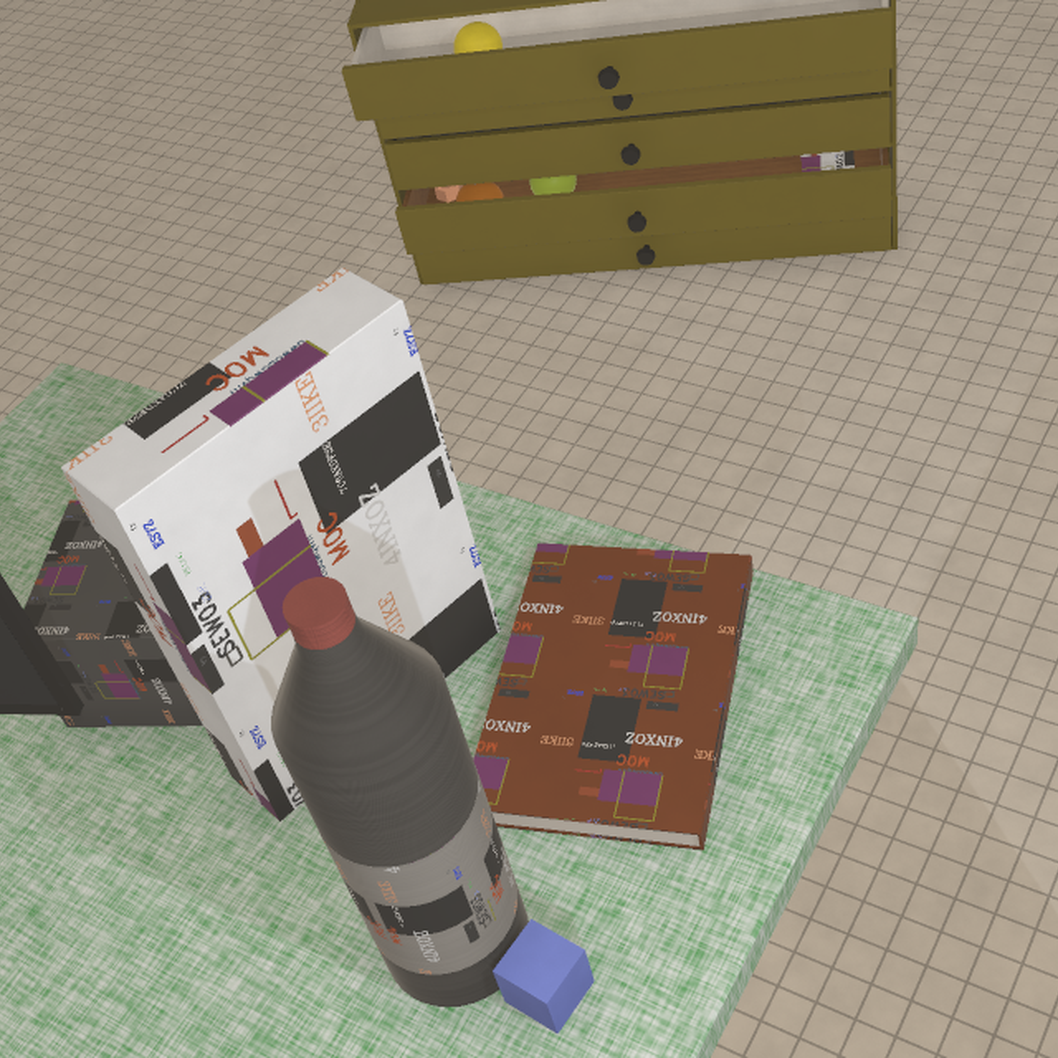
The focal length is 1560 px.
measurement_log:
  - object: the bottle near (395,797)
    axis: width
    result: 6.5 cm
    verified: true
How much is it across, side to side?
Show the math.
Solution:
Physical size ≈ 6.5 cm (as stated)
So the width is 6.5 cm.
